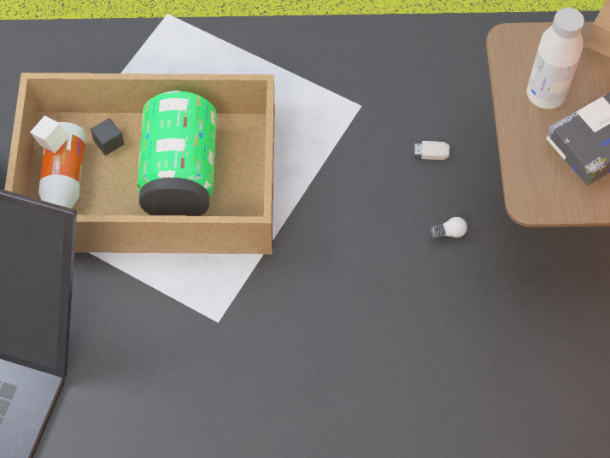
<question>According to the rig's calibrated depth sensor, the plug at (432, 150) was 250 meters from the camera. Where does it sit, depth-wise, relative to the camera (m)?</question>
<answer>I think there's been a mix-up: it looks like 1.5 meters, not 250 meters.</answer>
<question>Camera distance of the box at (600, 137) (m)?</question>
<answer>1.34 meters</answer>
